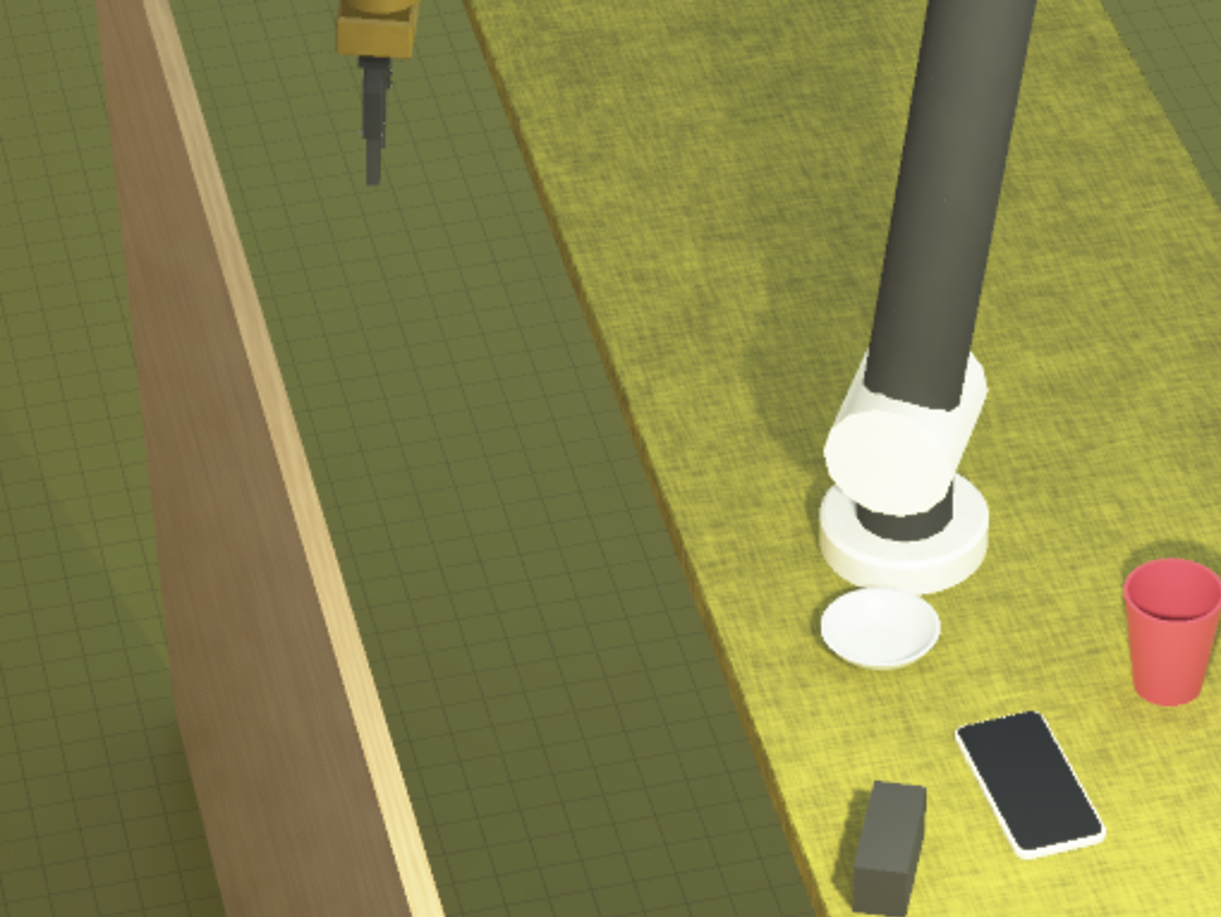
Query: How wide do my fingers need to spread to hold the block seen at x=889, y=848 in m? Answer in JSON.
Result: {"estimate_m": 0.04}
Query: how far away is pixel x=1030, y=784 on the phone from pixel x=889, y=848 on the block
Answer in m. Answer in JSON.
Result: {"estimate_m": 0.16}
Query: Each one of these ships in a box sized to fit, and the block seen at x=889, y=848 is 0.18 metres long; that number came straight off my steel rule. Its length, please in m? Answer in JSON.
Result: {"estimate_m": 0.18}
